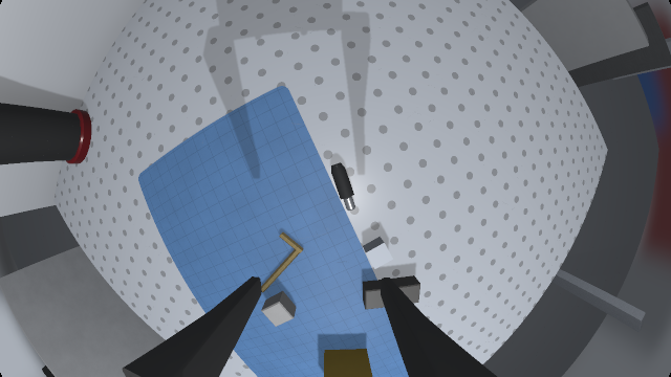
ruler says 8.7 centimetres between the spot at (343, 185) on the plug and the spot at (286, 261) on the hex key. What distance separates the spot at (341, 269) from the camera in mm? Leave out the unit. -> 217
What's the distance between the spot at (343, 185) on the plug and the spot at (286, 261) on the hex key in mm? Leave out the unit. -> 87
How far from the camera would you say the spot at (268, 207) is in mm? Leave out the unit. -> 209
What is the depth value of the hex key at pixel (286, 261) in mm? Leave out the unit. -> 209
